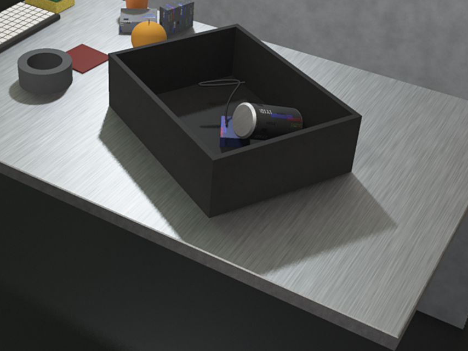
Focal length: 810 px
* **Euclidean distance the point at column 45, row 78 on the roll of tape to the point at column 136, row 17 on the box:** 0.36 m
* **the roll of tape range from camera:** 1.67 m
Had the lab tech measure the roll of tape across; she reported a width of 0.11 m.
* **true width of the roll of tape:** 0.11 m
